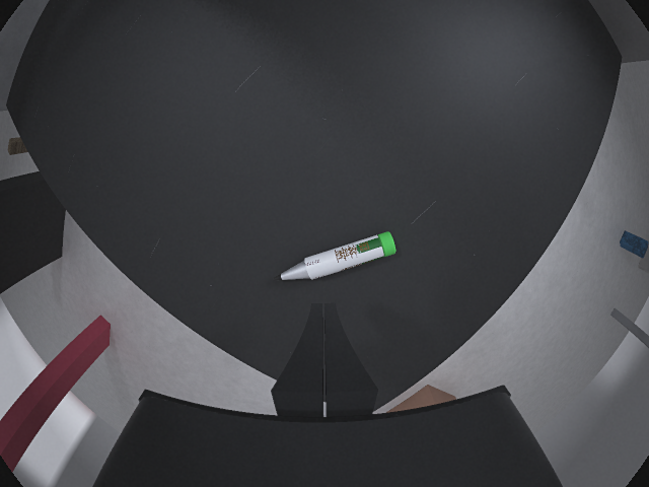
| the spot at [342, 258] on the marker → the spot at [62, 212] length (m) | 1.6 |
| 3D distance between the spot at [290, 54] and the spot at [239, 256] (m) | 0.15 |
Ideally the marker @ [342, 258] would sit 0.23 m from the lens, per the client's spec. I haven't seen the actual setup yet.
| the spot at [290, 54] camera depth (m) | 0.13 |
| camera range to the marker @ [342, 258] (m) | 0.16 |
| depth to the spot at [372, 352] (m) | 0.21 |
